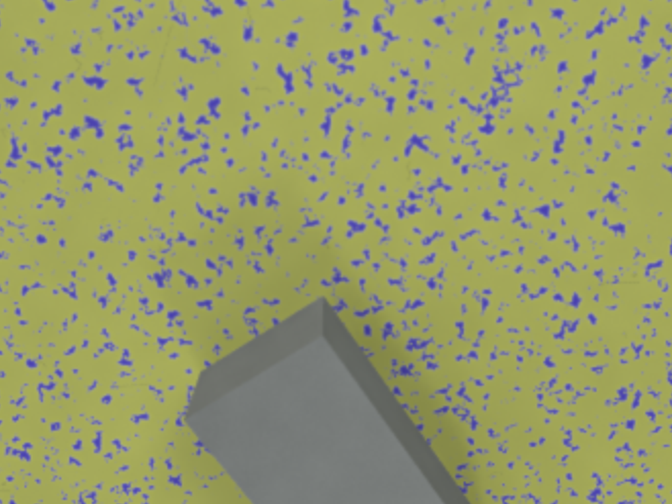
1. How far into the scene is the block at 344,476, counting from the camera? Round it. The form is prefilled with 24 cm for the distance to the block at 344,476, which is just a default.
That's 17 cm.
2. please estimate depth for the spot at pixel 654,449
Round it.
About 20 cm from the camera.
